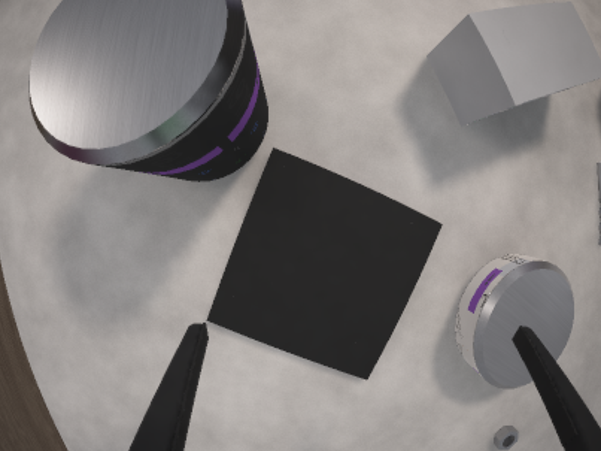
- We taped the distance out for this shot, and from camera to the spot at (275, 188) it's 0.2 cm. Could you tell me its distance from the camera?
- Roughly 19 cm. The 0.2 cm figure must have the wrong number or unit.
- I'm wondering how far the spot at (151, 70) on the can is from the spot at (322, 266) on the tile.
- About 14 cm.
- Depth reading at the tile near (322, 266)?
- About 19 cm.
